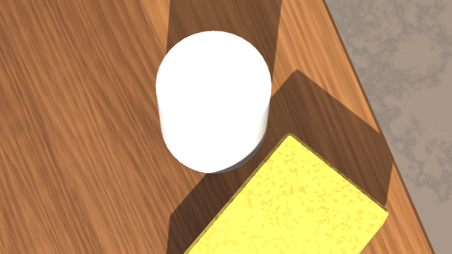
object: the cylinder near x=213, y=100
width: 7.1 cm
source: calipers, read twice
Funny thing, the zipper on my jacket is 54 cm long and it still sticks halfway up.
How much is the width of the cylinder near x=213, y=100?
The stated value is 7.1 cm.
